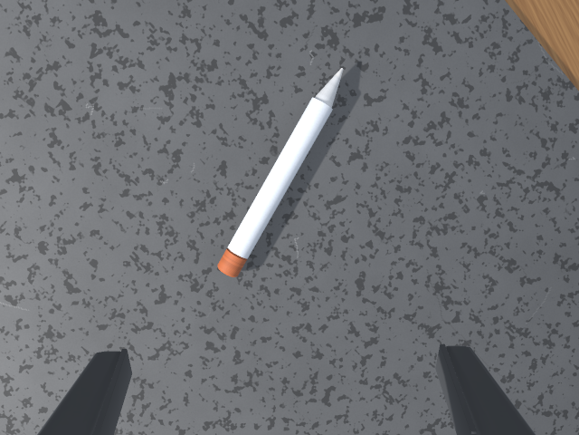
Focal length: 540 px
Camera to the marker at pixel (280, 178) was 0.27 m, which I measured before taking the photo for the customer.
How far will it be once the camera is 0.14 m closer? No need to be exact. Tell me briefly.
That comes to 0.13 m.
